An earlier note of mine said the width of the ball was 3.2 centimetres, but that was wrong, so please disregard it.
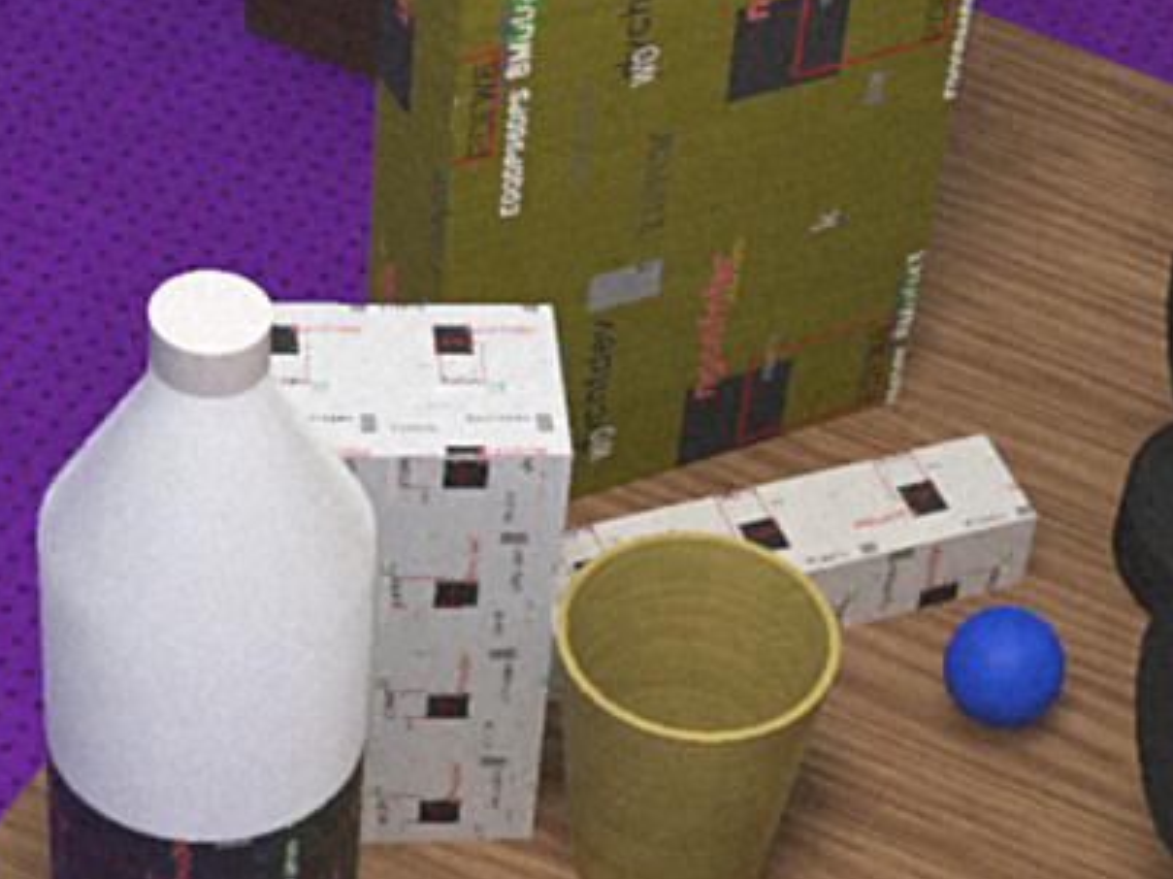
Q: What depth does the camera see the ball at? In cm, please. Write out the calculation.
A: Actual span ≈ 4.1 cm
Opposite edges: (944, 666), (1063, 666)
Apparent span = 1063 - 944 = 119 px
Focal length ≈ 3790 px
Distance from the camera = focal length × actual span / apparent span = 3790 × 4.1 / 119 = 130.6 cm
